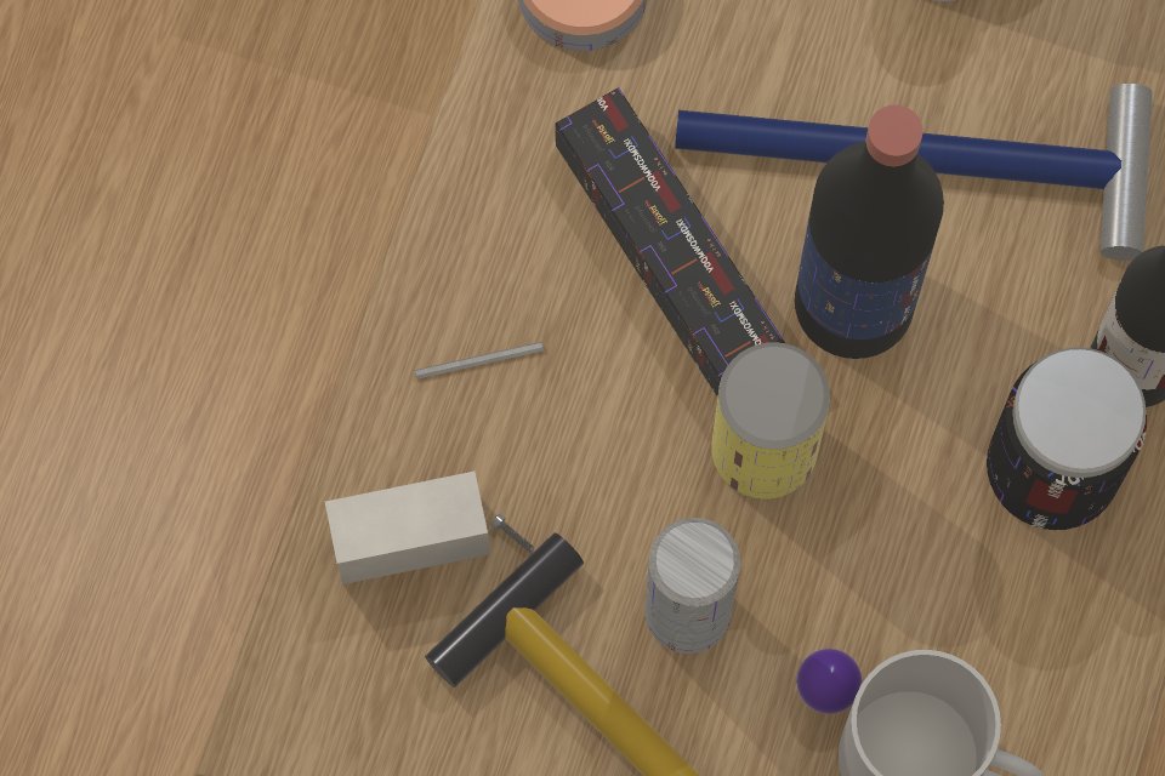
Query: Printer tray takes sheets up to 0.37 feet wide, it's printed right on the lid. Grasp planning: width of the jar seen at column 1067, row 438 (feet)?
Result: around 0.3 feet
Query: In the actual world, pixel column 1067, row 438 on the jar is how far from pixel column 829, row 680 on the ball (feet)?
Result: around 0.7 feet
